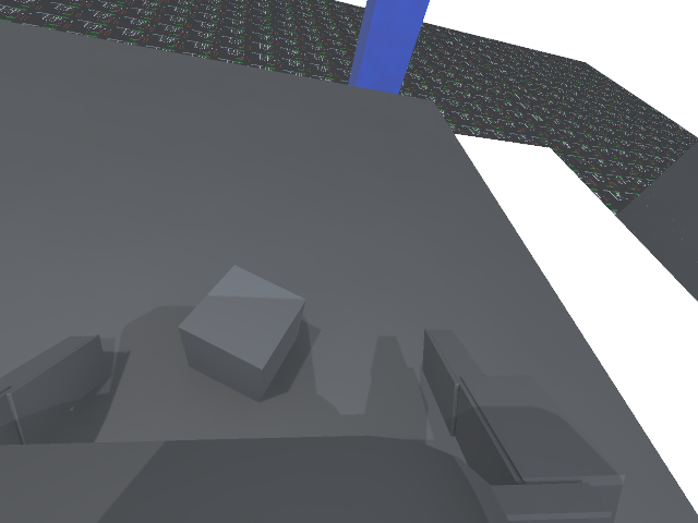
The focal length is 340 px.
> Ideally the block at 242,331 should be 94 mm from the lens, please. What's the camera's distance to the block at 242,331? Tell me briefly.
About 111 mm from the camera.
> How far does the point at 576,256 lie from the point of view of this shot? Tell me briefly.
240 mm, roughly.
